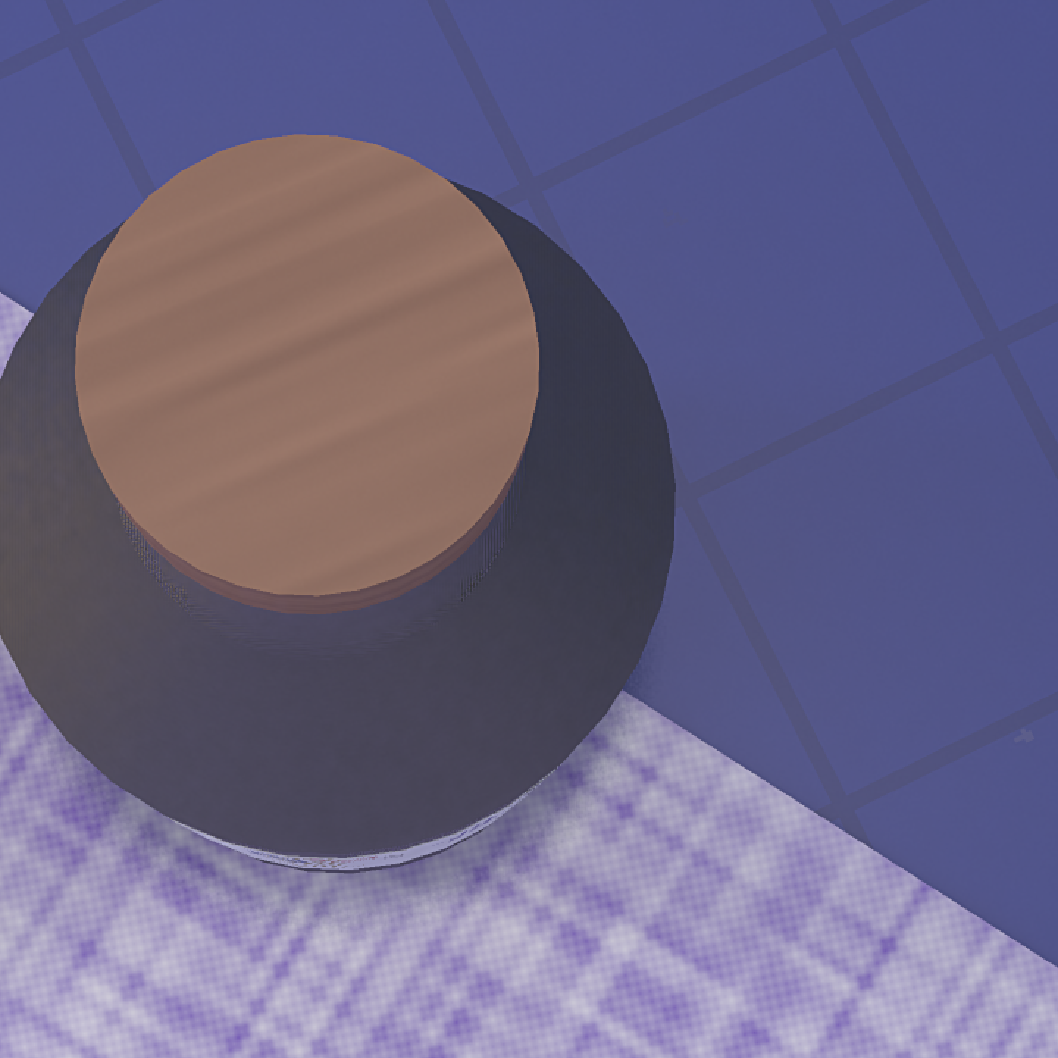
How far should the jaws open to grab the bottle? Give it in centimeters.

5.9

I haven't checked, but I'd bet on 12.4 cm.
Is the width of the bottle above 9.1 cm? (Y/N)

N

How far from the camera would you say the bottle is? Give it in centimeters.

28.2

